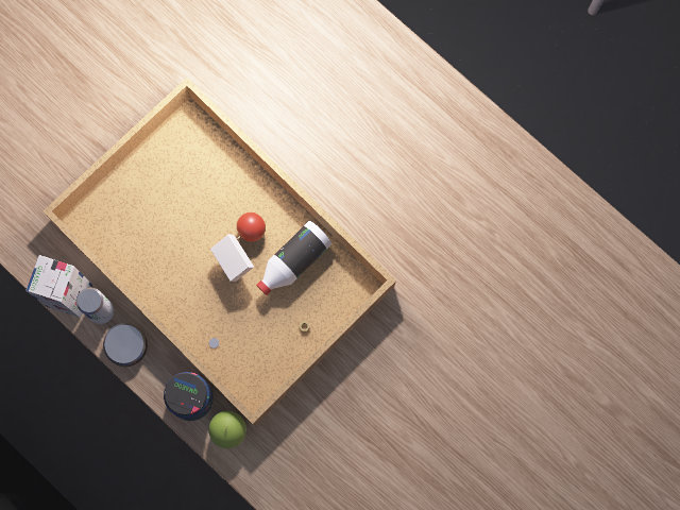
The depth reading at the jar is 8 ft.
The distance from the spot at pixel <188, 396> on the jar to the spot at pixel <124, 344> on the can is 0.6 ft.
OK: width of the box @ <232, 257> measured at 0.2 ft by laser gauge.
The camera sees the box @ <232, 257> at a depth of 8.8 ft.
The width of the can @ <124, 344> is 0.3 ft.
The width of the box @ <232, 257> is 0.2 ft.
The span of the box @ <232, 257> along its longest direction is 0.3 ft.
